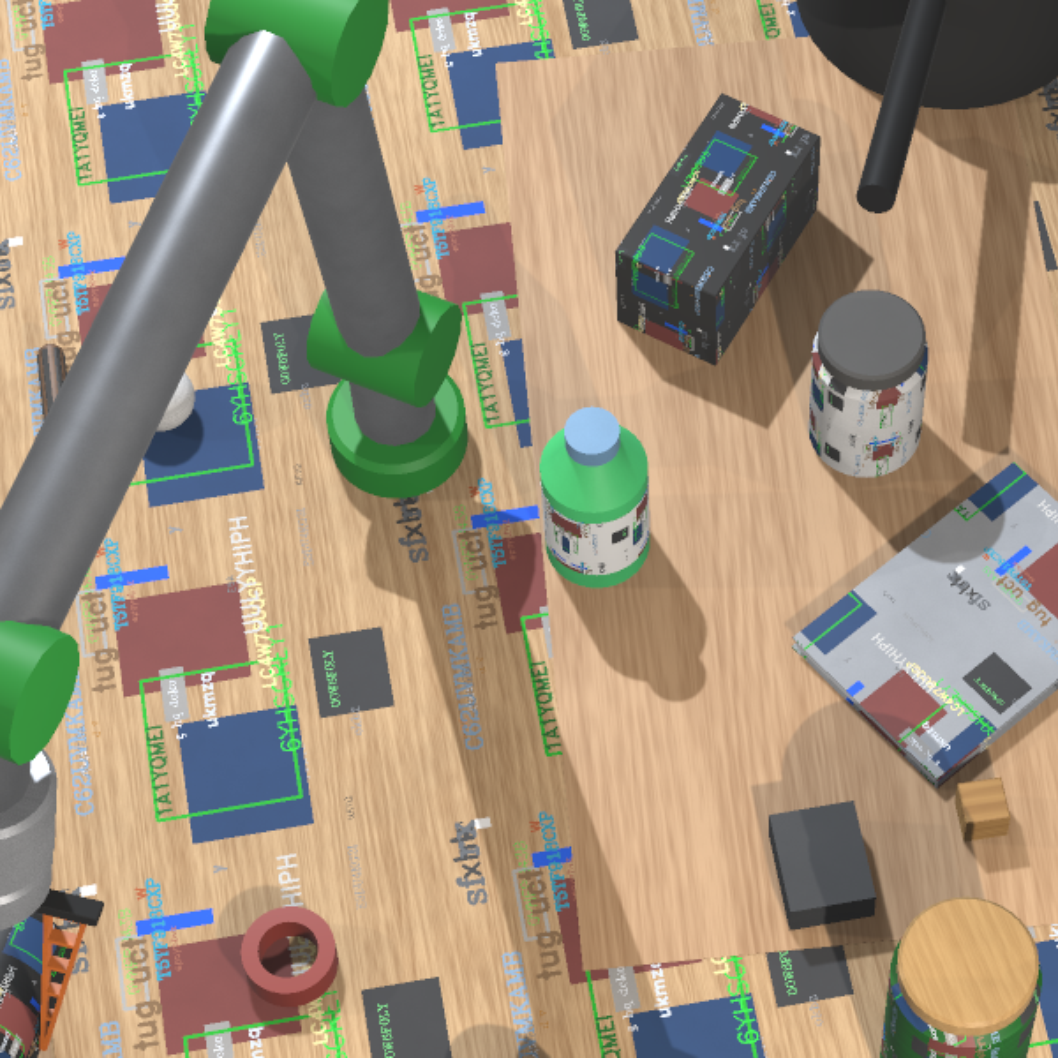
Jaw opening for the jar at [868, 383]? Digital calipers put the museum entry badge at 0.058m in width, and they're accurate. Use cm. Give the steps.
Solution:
Depth ≈ 197.7 cm
Edge pixels: (812, 378), (924, 389)
Apparent size = √((924 - 812)² + (389 - 378)²) = 113 px
Focal length ≈ 3550 px
Actual size = depth × apparent size / focal length = 197.7 × 113 / 3550 = 6.3 cm
